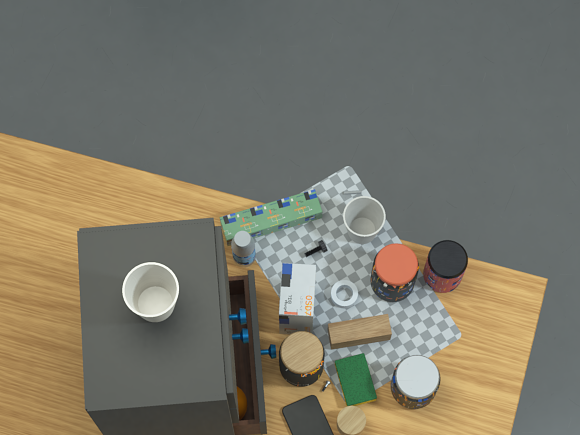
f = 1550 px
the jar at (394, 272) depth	2.8 m
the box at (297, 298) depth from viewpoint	2.75 m
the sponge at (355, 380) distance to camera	2.84 m
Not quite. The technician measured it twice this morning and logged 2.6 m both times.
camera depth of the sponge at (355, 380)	2.6 m
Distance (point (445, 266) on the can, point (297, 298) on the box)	0.26 m
